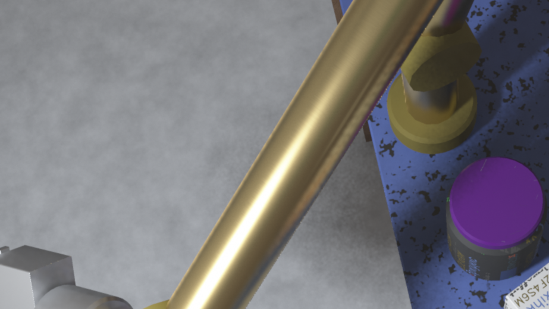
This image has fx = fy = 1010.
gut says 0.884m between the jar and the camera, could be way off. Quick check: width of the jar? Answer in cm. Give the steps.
Depth ≈ 86.7 cm
Edges: (446, 218), (545, 218)
Span in the image = 545 − 446 = 99 px
Actual span = depth × span in the image ÷ focal length = 86.7 × 99 ÷ 1010 = 8.5 cm
